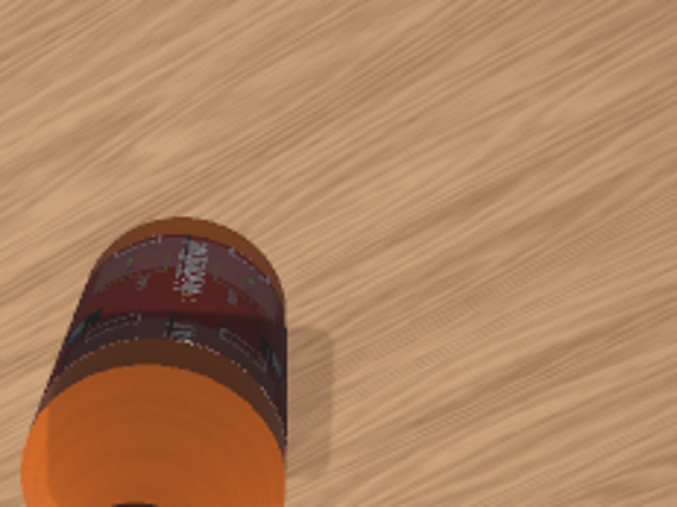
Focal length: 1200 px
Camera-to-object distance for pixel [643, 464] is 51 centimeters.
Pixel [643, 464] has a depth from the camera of 51 centimeters.
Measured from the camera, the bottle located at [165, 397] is 34 centimeters away.
